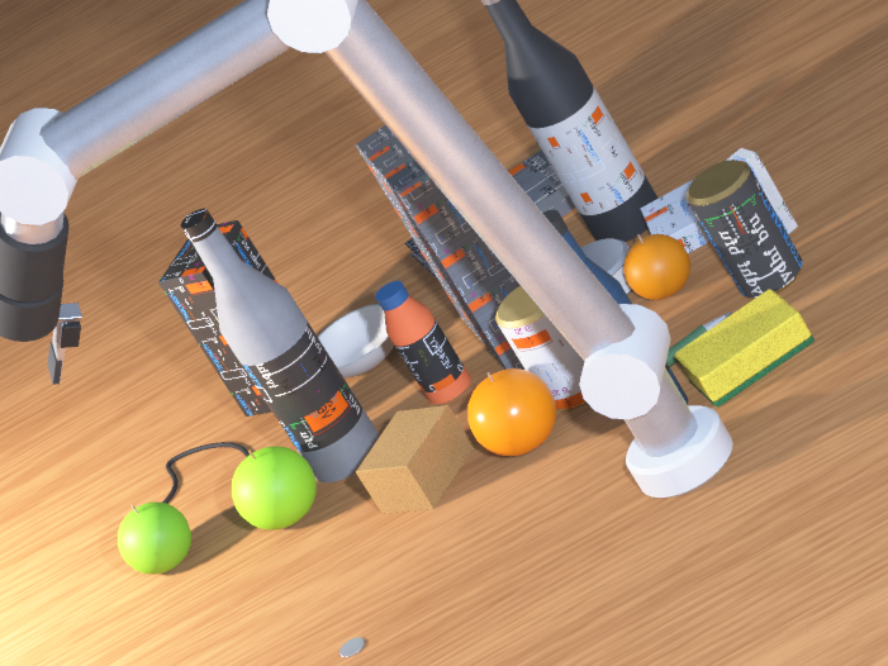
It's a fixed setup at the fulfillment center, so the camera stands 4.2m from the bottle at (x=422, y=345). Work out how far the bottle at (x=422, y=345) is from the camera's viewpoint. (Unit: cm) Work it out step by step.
Distance = 420.0 cm, as given
Answer: 420.0 cm
